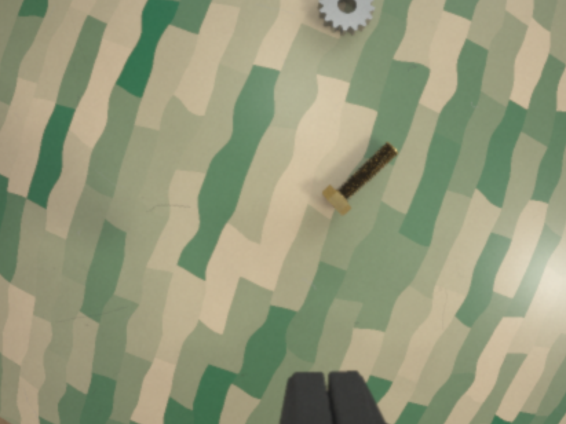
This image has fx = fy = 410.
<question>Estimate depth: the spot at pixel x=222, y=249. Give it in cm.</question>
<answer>18.9 cm</answer>
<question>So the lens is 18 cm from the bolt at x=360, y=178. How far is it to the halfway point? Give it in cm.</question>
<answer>9 cm</answer>
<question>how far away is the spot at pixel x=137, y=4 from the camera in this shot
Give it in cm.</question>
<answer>18 cm</answer>
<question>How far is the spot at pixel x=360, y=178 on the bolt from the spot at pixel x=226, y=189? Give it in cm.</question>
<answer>6.1 cm</answer>
